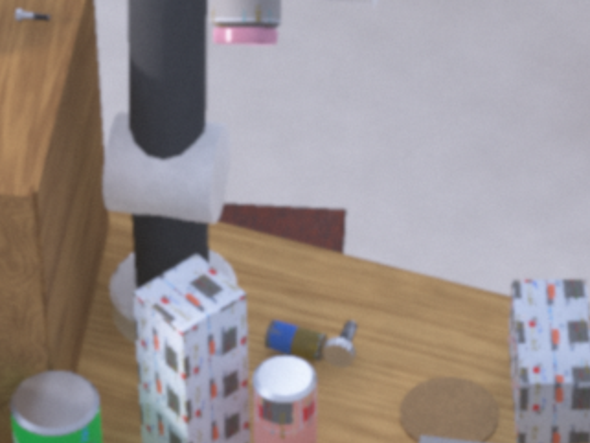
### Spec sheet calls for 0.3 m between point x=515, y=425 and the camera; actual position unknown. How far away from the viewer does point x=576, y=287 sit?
About 2.88 m.

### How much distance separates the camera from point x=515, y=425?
About 2.86 m.

